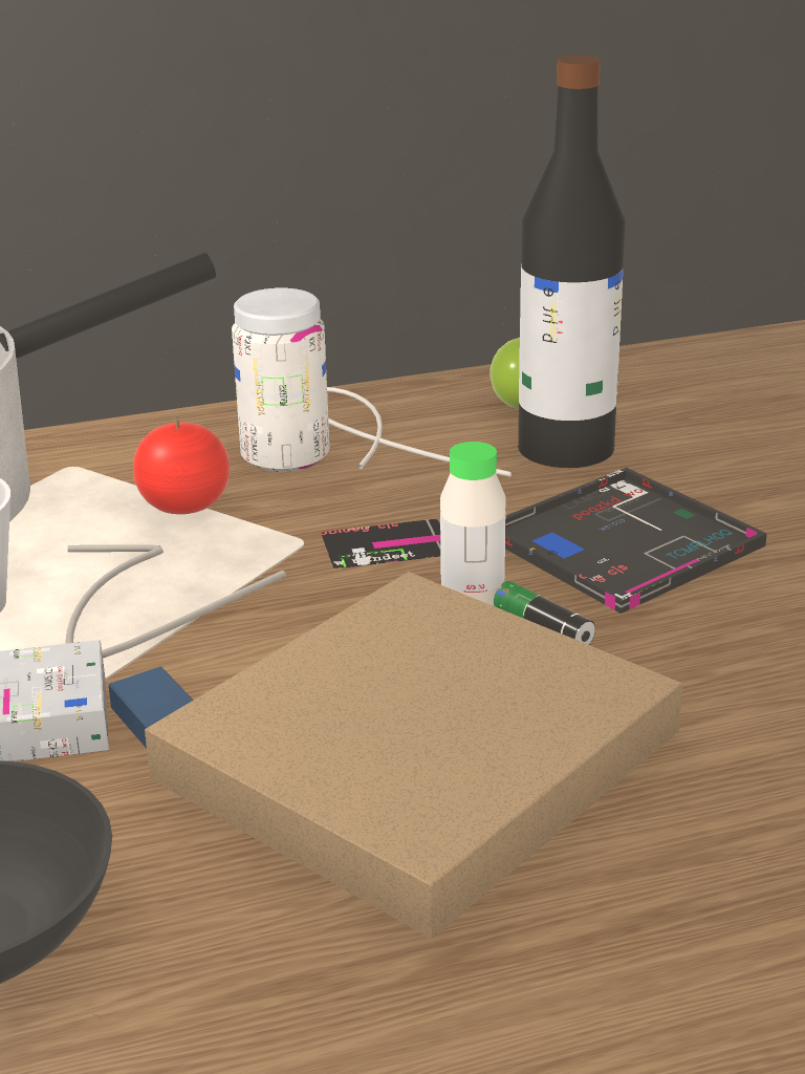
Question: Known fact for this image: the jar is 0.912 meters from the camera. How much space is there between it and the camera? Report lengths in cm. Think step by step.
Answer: Depth ≈ 91.2 cm (from the question)
There's nothing to calculate: the depth is 91.2 cm.
